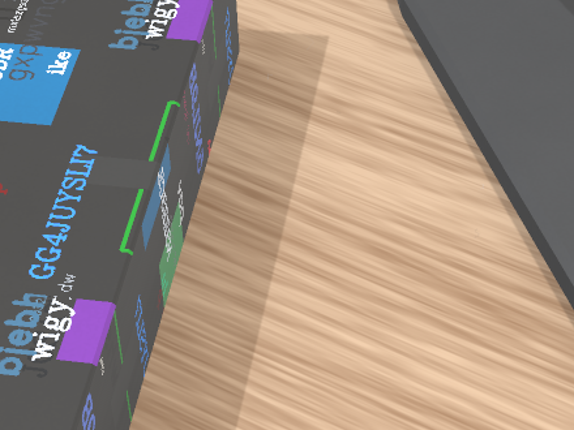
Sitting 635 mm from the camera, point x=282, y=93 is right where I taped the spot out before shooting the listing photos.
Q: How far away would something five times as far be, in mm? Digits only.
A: 3175
